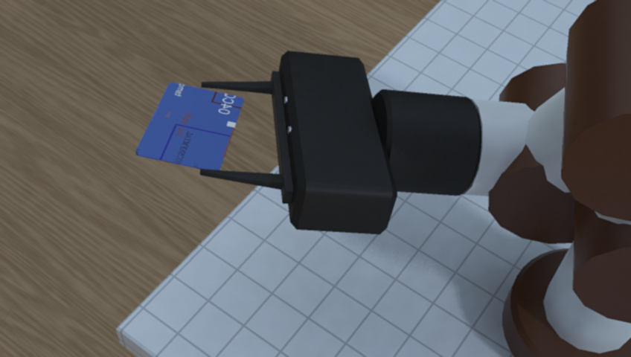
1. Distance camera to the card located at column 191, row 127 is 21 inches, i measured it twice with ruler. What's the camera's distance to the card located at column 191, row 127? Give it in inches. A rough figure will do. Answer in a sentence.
The card located at column 191, row 127 sits 21 inches from the camera.
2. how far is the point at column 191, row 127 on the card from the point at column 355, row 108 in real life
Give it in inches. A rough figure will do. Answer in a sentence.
In the real scene, the point at column 191, row 127 on the card and the point at column 355, row 108 are separated by 4 inches, point to point.
